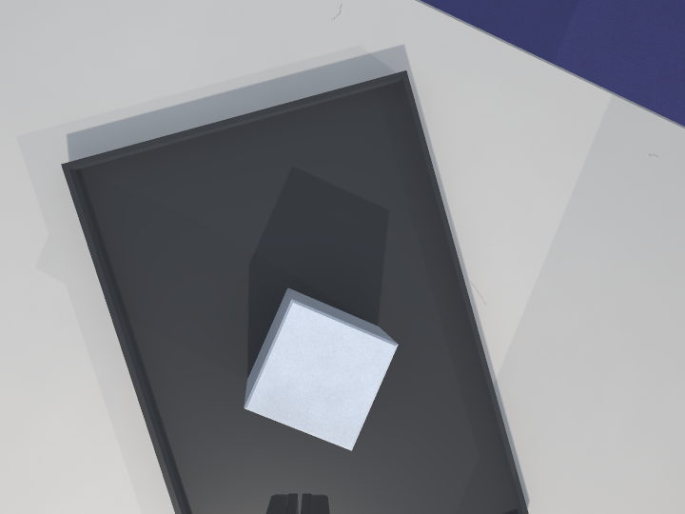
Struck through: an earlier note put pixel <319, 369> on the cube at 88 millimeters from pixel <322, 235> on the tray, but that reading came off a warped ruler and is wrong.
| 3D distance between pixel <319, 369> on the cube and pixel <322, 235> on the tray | 73 millimeters |
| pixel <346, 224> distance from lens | 300 millimeters |
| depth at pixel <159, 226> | 289 millimeters |
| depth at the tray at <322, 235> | 299 millimeters |
